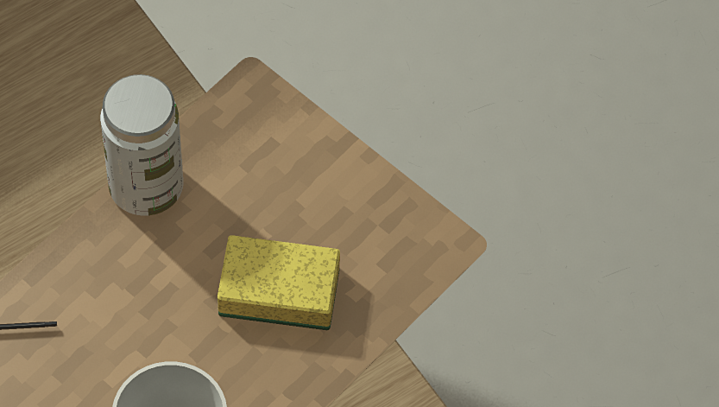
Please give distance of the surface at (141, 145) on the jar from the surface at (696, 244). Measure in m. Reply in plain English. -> Somewhere around 1.14m.
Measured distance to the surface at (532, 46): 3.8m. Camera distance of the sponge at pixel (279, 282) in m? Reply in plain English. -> It's 2.64m away.
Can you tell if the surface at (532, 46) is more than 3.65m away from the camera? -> yes
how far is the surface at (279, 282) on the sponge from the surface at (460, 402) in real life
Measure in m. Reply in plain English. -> It comes to 0.95m.
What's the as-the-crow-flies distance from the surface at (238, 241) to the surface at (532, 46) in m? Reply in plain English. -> Straight line: 1.2m.
